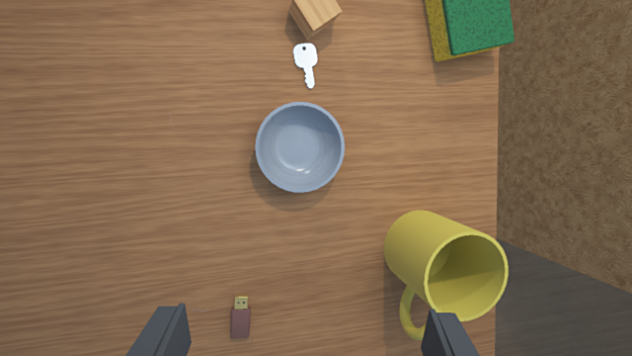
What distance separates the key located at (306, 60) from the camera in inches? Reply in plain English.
The depth at the key located at (306, 60) is 12.9 inches.
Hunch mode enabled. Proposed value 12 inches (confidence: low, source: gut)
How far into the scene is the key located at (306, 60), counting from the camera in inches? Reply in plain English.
The depth of the key located at (306, 60) is 12.9 inches.
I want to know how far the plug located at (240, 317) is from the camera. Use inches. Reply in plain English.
The plug located at (240, 317) is at a depth of 13.4 inches.
